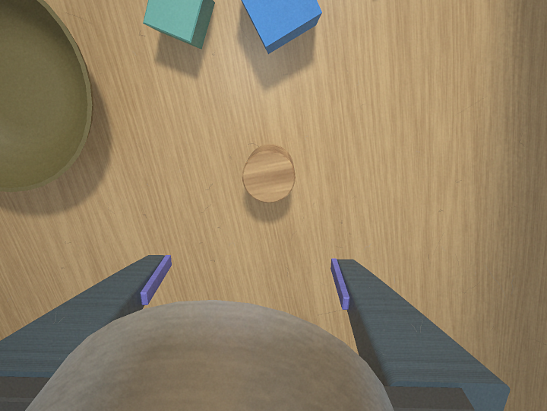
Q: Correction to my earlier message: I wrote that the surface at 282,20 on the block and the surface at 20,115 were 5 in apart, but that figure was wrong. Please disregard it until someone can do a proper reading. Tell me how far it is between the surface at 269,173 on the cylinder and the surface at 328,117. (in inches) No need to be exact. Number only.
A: 3
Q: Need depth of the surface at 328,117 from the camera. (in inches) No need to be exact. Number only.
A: 10
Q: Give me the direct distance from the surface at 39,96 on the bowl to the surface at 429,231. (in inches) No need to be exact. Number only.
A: 13
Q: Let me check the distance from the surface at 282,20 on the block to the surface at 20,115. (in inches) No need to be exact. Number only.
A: 8
